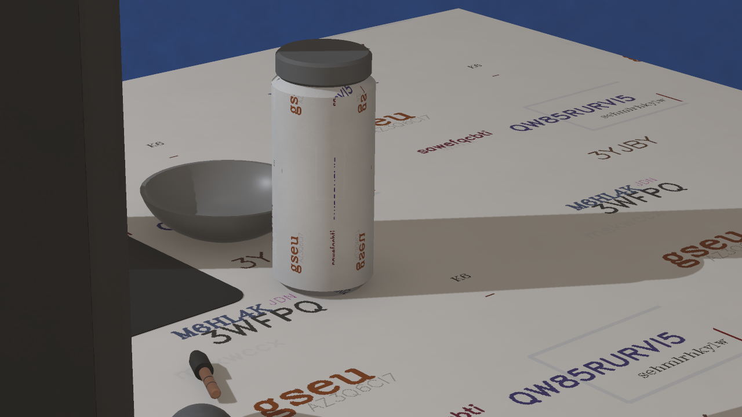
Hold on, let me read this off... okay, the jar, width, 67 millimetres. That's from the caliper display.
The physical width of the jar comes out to 67 millimetres.
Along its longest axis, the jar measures 170 millimetres.
